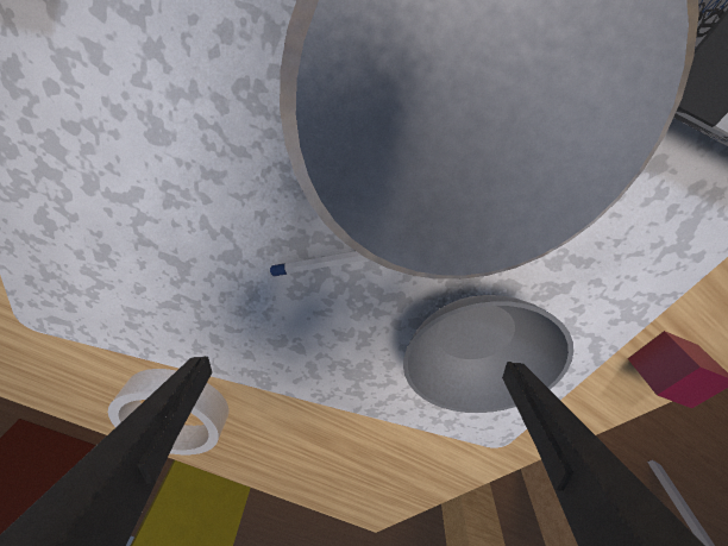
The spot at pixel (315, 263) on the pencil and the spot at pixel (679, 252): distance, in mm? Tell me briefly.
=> That's roughly 214 mm.
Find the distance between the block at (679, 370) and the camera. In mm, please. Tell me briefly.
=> 212 mm from the camera.
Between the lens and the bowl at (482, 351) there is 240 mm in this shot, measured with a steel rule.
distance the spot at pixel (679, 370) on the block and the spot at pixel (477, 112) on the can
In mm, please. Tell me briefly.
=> 251 mm
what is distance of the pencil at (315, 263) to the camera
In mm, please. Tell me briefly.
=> 200 mm from the camera.
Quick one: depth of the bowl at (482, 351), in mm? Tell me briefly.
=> 240 mm from the camera.
